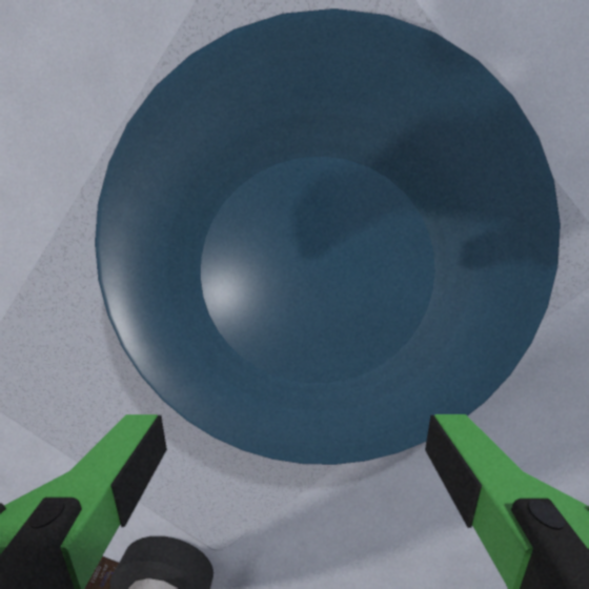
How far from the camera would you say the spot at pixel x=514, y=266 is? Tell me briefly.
Roughly 14.5 cm from the viewpoint.
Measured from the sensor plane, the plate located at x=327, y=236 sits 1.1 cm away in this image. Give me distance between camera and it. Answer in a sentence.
1.1 cm can't be right. It looks like about 15.8 cm.
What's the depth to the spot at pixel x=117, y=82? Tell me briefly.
Close to 14.7 cm.
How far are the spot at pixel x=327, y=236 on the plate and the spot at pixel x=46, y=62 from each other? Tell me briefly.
Around 17.5 cm, point to point.
